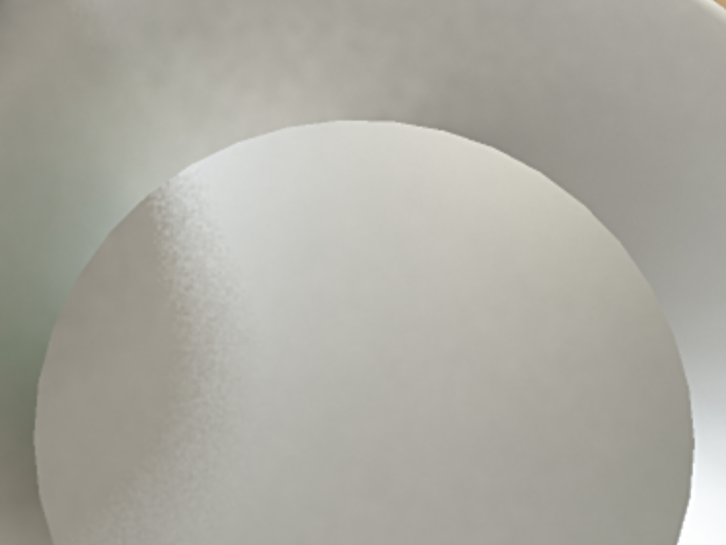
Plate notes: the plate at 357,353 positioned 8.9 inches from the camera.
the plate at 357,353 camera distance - 8.9 inches.
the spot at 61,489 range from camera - 8.5 inches.
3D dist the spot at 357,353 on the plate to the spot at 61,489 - 2 inches.
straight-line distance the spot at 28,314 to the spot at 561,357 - 3.4 inches.
